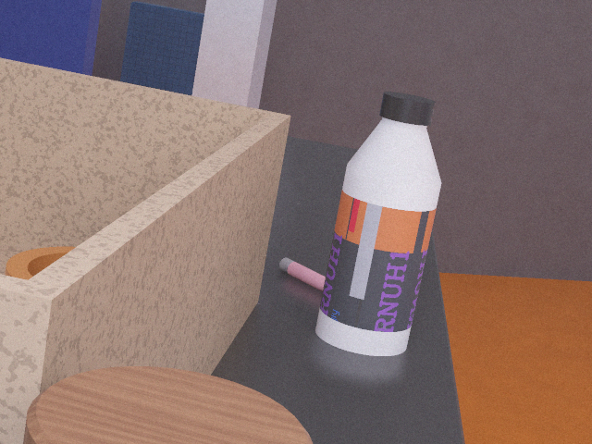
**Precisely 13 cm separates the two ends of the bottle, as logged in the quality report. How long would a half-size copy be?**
6.5 cm

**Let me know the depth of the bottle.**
Roughly 53.8 cm

